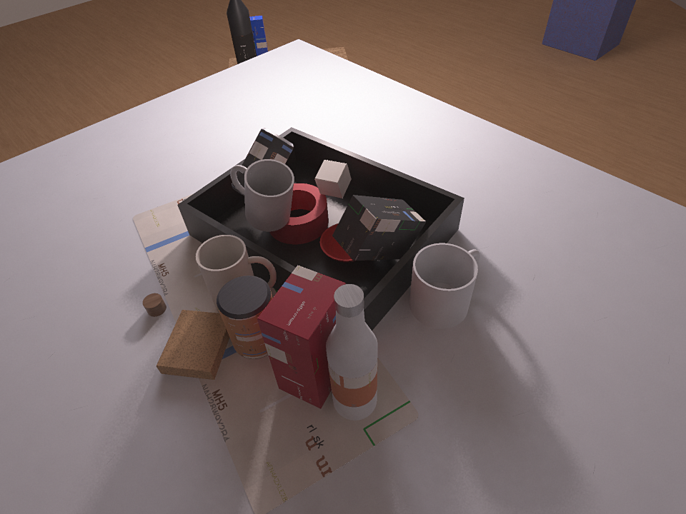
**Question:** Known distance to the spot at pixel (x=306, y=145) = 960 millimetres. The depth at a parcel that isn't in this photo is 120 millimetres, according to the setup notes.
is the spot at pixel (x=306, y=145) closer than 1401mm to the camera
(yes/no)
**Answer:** Yes.

